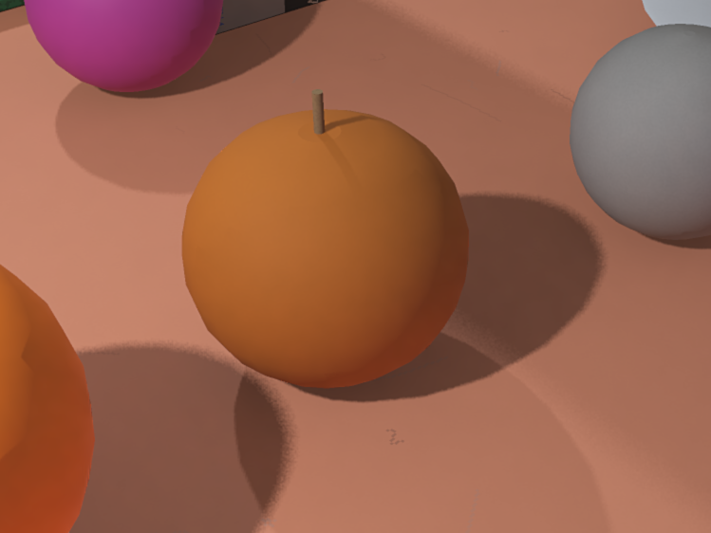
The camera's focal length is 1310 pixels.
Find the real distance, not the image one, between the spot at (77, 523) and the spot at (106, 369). Measured point to point, the spot at (77, 523) and the spot at (106, 369) are 2.1 in apart.
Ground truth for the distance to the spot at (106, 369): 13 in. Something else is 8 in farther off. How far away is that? That would be 21 in.
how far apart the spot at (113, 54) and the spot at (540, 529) The 3D distance between the spot at (113, 54) and the spot at (540, 529) comes to 8.7 in.
